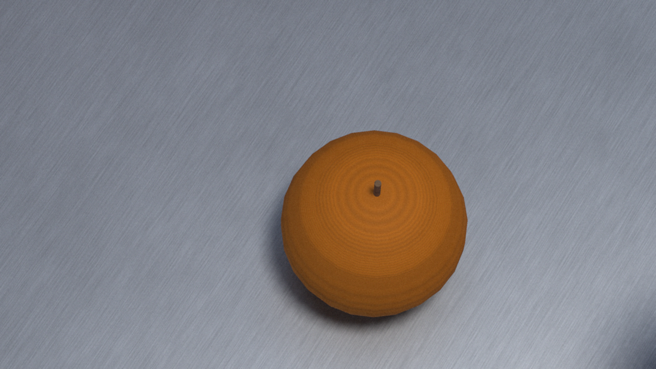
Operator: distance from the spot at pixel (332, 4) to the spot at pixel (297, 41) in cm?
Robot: 2.2 centimetres
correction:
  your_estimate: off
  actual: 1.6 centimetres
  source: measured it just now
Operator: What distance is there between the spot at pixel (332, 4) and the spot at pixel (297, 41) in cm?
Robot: 1.6 centimetres
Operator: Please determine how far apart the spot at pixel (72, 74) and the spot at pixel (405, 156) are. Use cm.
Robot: 11.3 centimetres
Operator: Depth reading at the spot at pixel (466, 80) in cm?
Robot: 59.1 centimetres
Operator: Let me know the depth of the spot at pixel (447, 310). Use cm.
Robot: 56.6 centimetres
